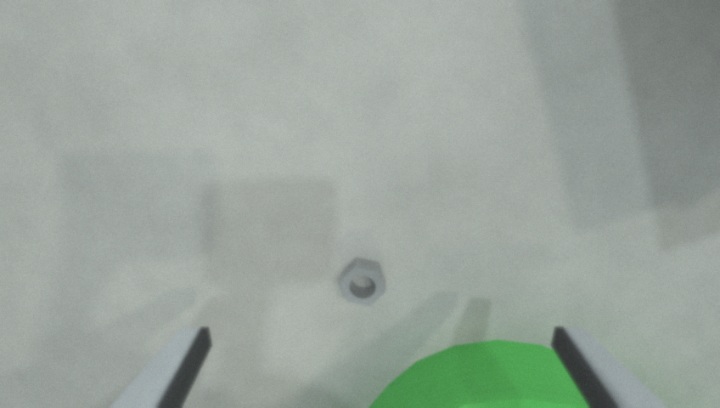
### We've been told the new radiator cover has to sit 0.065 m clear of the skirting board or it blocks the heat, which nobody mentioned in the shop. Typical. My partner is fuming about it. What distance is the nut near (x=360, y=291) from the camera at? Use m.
0.132 m

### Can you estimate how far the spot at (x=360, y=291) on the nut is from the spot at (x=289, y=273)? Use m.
0.025 m

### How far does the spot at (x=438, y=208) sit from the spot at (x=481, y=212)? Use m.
0.013 m

